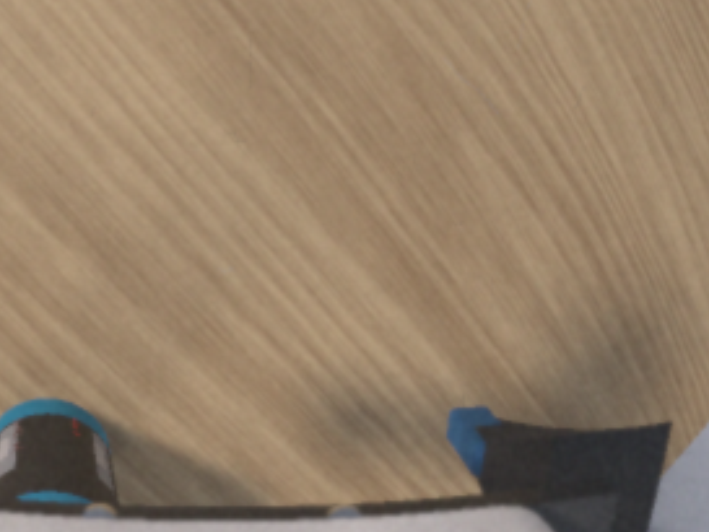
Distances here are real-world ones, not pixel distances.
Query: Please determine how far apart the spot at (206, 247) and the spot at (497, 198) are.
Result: around 146 millimeters
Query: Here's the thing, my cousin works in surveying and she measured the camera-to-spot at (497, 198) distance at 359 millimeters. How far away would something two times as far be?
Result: 718 millimeters
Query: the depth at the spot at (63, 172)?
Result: around 275 millimeters
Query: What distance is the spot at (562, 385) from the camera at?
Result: around 412 millimeters
